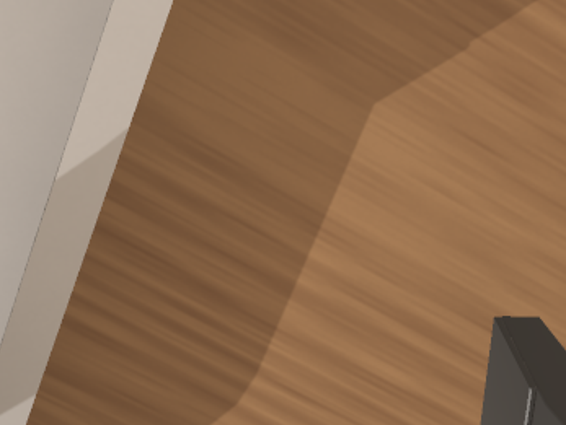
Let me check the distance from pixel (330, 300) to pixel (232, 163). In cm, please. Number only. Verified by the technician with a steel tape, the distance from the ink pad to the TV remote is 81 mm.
2.8
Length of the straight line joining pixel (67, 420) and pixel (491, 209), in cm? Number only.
7.7
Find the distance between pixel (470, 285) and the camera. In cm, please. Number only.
16.6
